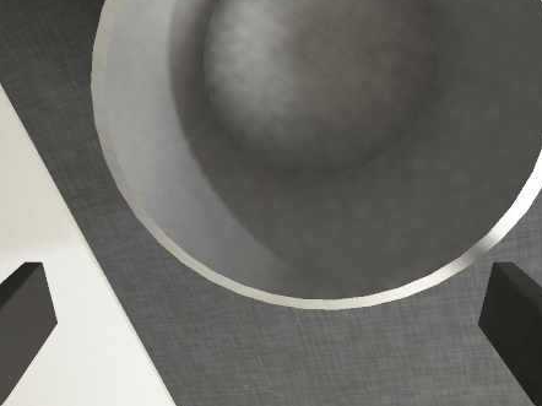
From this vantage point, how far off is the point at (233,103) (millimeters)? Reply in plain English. Along the camera's viewing axis, the point at (233,103) is 152 millimetres out.
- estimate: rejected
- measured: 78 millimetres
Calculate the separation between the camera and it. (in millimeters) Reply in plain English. The distance between the lens and the point at (233,103) is 78 millimetres.
